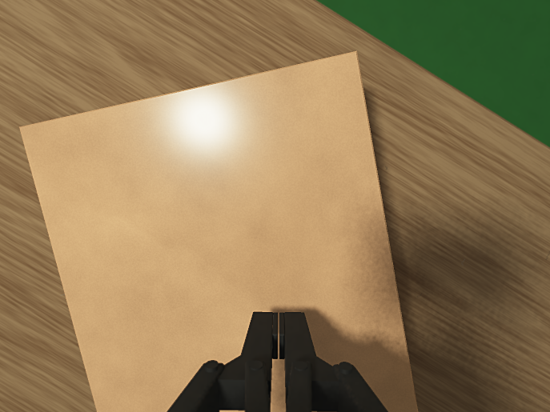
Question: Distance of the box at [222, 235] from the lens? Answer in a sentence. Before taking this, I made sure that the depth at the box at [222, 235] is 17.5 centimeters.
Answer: It's 17.5 centimeters away.

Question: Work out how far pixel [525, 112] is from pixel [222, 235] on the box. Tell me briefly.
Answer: 99.6 centimeters

